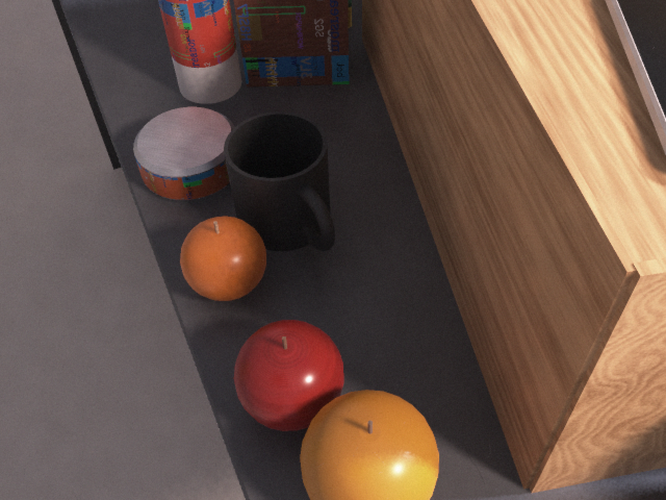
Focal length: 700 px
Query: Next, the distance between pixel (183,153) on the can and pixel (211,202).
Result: Looks like 4.5 cm.
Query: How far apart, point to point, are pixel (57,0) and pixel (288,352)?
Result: Estimated: 118.9 cm.
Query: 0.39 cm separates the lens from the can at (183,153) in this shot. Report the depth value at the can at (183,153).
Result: 0.39 cm can't be right. It looks like about 55.9 cm.
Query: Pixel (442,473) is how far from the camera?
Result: About 42.1 cm from the camera.
